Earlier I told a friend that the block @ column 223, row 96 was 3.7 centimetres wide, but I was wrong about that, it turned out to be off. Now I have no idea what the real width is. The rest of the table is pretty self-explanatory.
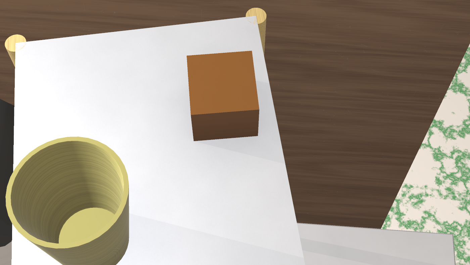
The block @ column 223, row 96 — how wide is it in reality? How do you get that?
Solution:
Distance: about 49.8 cm
Endpoints: (189, 98), (257, 93)
Span in pixels = sqrt((257 - 189)^2 + (98 - 93)^2) = 68 px
Focal length: about 700 px
Real span = distance * span in pixels / focal length = 49.8 * 68 / 700 = 4.8 cm
